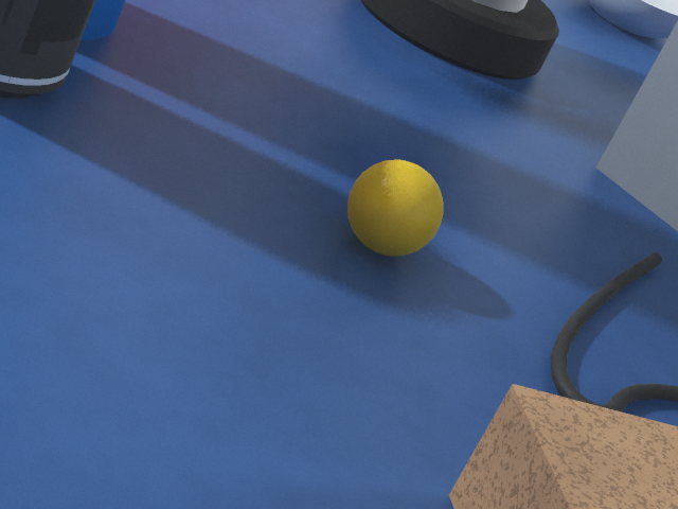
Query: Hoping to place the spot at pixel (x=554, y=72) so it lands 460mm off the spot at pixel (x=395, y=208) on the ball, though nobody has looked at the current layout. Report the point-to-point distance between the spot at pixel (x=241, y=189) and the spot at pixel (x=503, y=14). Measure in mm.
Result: 345mm
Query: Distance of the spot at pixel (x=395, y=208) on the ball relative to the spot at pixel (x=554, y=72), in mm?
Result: 408mm
